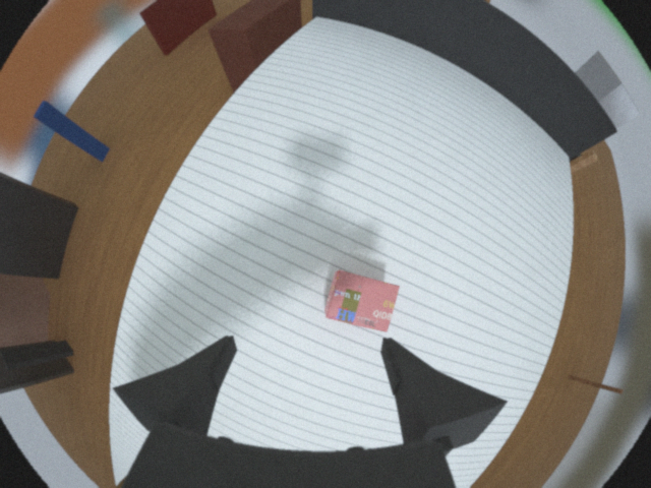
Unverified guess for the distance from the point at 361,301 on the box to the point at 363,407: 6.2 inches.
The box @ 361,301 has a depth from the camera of 8.5 inches.
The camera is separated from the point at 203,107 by 52.1 inches.
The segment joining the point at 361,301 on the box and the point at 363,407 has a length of 6.7 inches.
